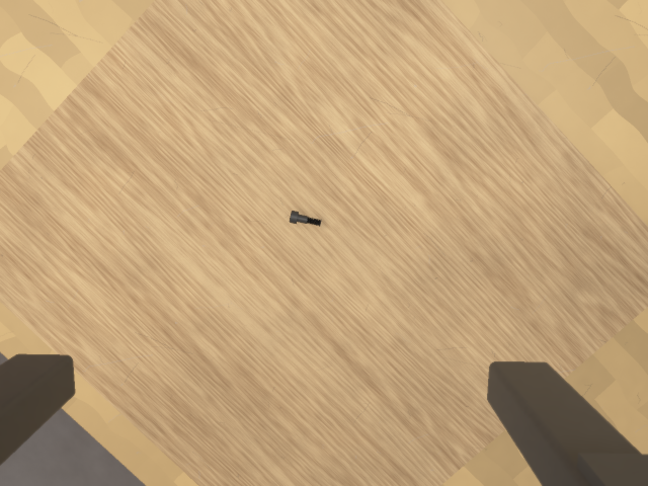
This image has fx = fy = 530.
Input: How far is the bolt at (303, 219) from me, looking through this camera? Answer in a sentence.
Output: That's 38.5 cm.
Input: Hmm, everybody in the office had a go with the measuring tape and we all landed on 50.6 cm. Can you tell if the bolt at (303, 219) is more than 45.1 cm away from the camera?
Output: Yes
